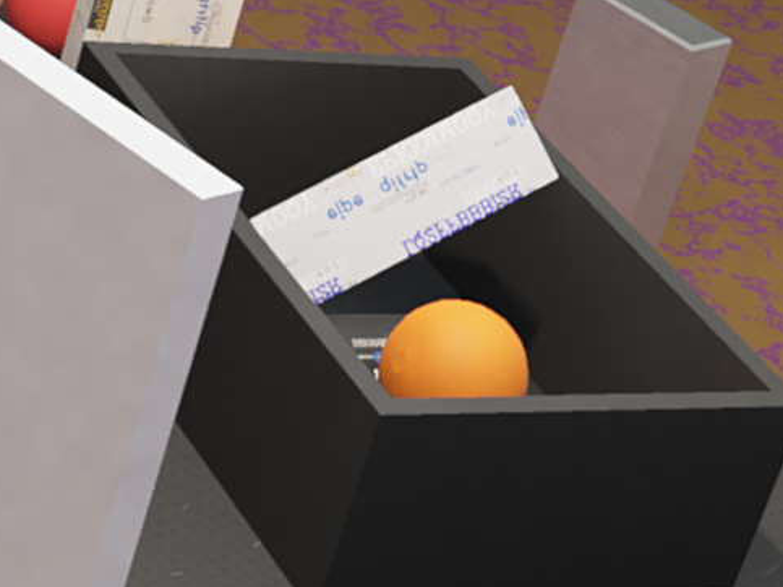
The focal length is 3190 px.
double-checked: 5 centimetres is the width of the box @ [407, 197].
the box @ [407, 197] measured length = 15 centimetres
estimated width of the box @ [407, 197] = 5 centimetres
